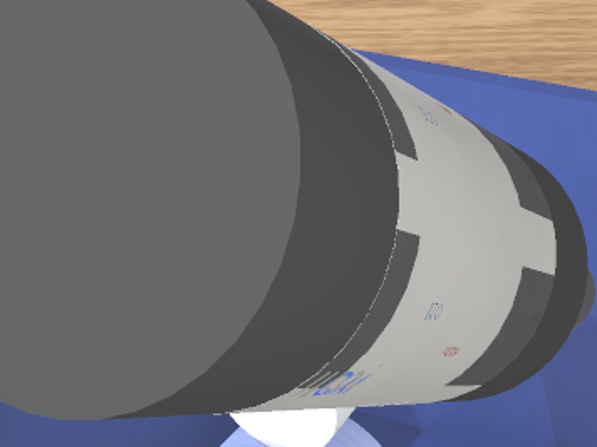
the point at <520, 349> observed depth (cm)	32
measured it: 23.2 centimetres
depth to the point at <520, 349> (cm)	23.2
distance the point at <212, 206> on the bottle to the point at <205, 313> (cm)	1.2
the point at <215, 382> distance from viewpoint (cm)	14.3
